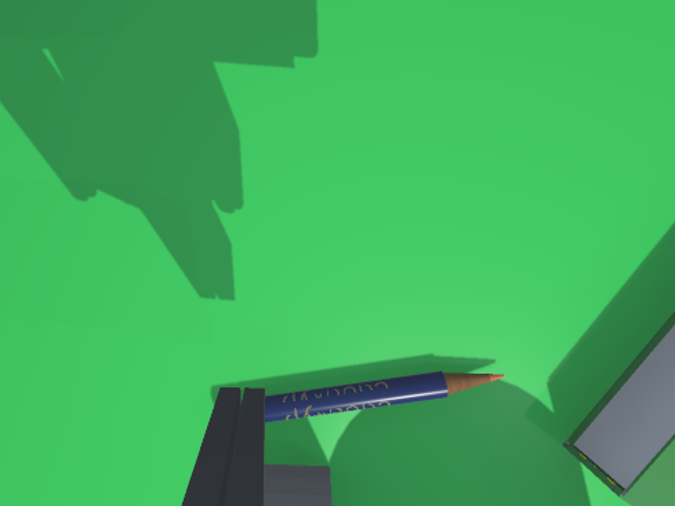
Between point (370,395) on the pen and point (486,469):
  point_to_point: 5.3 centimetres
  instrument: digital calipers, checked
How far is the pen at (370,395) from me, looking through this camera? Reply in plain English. 14 centimetres from the camera.
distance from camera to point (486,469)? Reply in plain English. 15.3 centimetres from the camera.
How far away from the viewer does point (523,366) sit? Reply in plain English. Depth: 15.1 centimetres.
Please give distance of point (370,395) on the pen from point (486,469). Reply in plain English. I get 5.3 centimetres.
